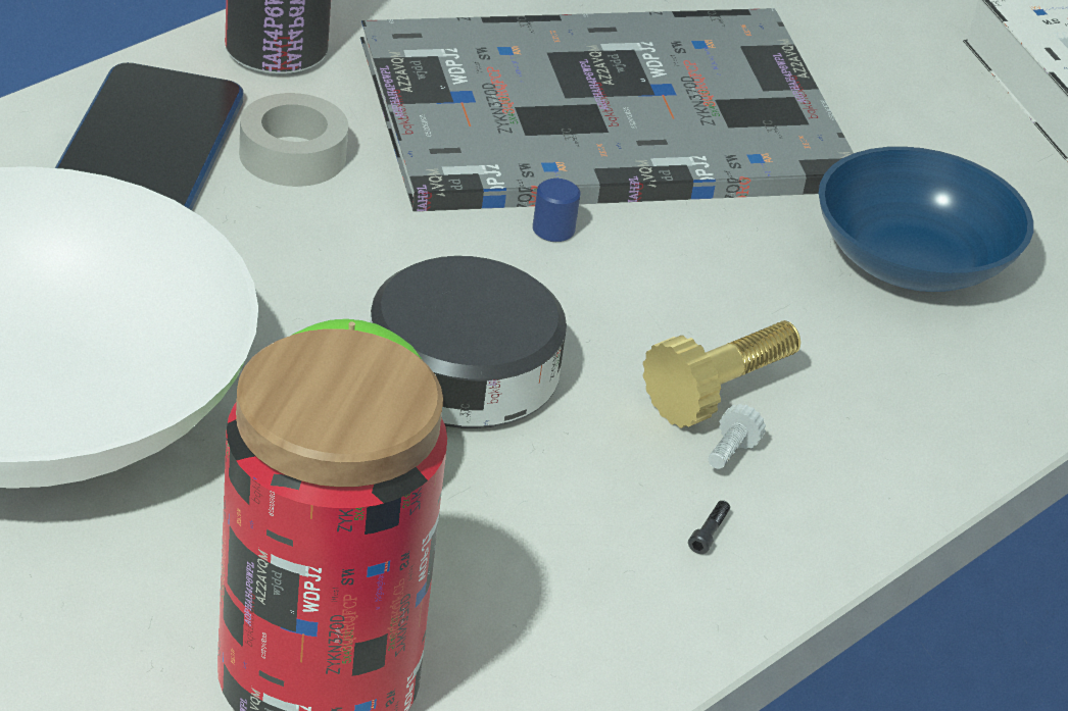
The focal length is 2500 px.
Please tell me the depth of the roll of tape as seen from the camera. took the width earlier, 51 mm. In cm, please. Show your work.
Actual size = 5.1 cm (as stated)
Opposite edges: (240, 139), (346, 139)
Size in pixels = 346 - 240 = 106 px
Depth = focal length * actual size / size in pixels = 2500 * 5.1 / 106 = 120.3 cm
